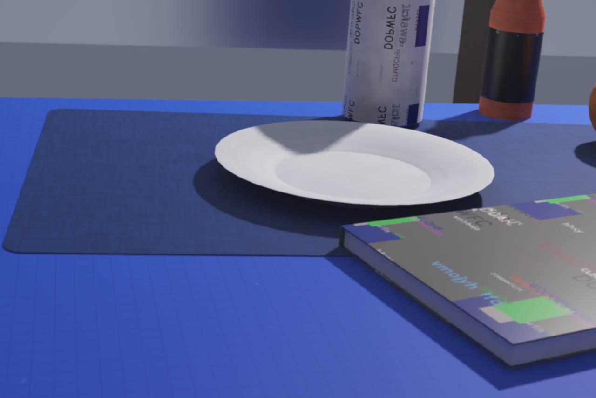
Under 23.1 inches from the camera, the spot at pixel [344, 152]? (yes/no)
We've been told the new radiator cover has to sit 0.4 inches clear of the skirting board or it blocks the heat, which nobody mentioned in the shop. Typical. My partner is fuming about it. no
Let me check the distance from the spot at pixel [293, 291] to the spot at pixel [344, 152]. 9.5 inches or so.
